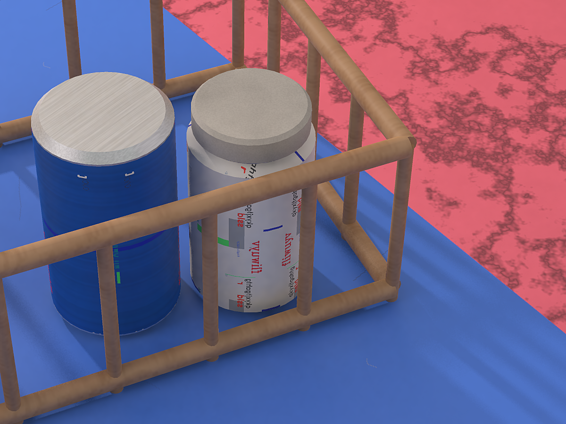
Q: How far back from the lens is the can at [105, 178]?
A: Approximately 67 cm.
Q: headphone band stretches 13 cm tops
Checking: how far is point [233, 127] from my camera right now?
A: Depth: 68 cm.
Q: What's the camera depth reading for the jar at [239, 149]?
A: Depth: 68 cm.
